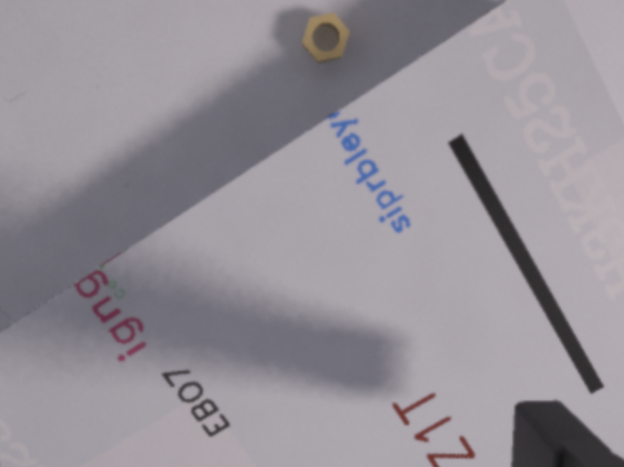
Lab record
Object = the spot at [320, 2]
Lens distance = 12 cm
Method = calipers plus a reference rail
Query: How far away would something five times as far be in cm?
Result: That would be 60 cm.
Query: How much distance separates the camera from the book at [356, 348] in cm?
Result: The depth is 12 cm.
